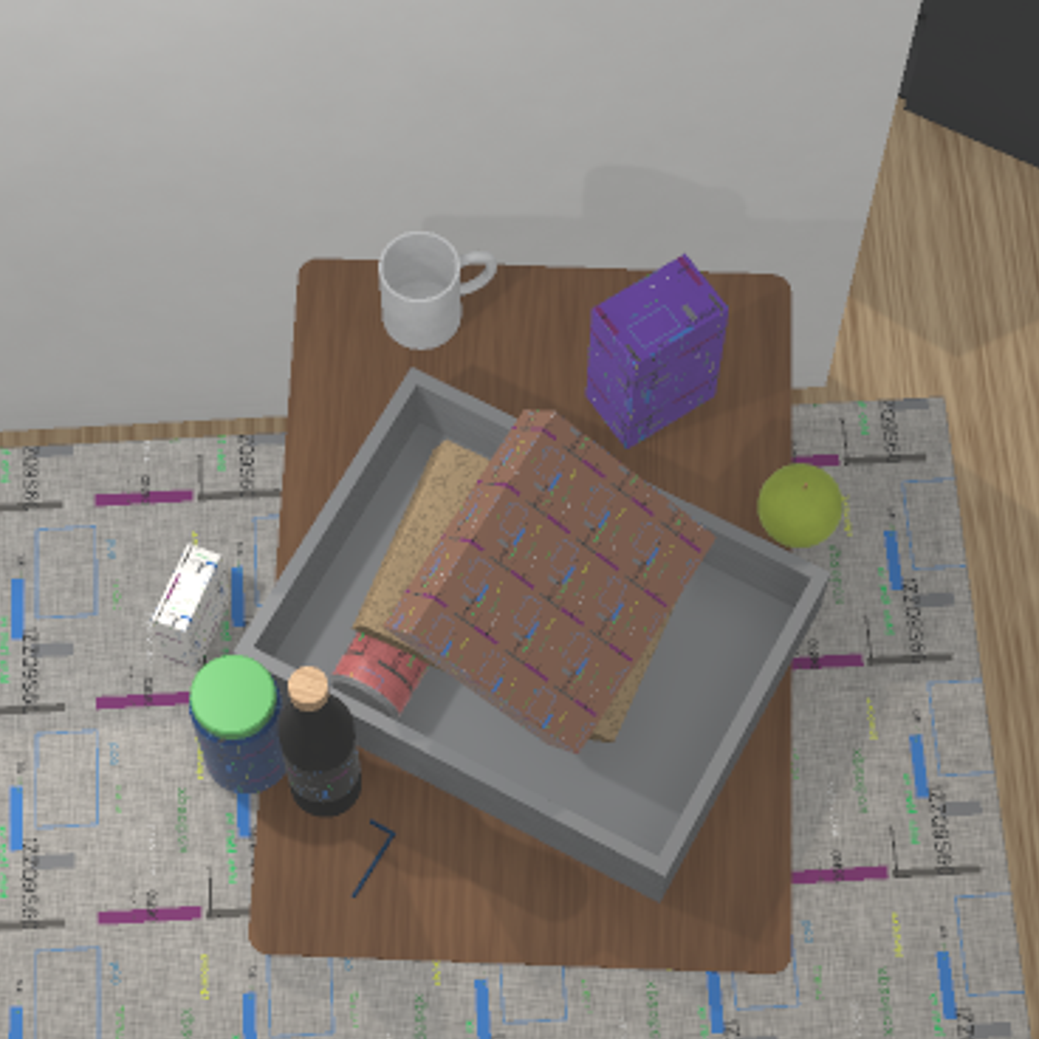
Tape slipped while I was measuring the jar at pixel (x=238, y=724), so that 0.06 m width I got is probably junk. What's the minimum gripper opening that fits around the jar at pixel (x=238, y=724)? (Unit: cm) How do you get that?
Depth: about 209.5 cm
Opposite edges: (196, 726), (278, 722)
Apparent span = sqrt((278 - 196)^2 + (726 - 722)^2) = 82 px
Focal length: about 2660 px
Actual span = depth * apparent span / focal length = 209.5 * 82 / 2660 = 6.5 cm
